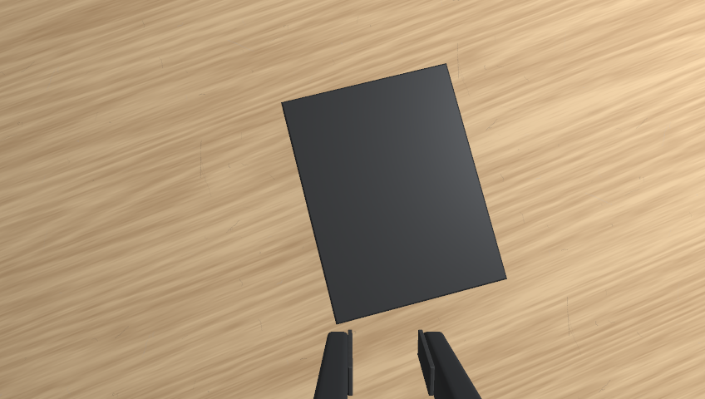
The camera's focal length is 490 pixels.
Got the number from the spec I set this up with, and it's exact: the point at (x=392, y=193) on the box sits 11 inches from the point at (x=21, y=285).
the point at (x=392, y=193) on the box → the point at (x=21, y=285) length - 11 inches
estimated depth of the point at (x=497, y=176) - 14.9 inches
